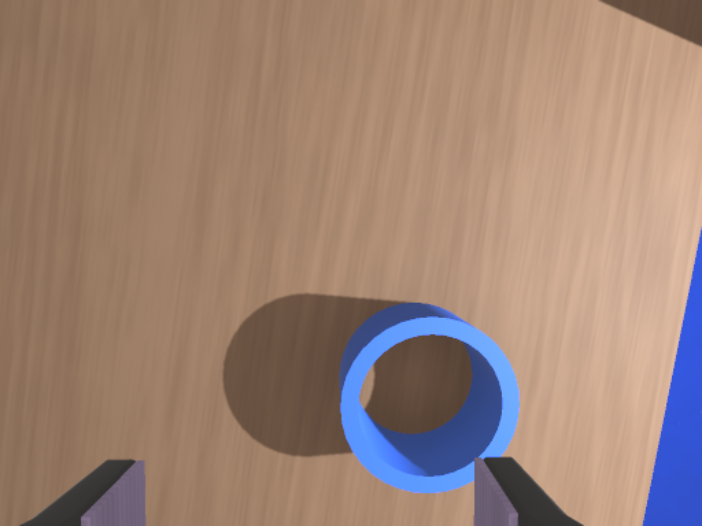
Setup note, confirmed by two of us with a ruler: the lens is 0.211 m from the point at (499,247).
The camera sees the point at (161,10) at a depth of 0.197 m.
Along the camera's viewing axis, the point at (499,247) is 0.211 m out.
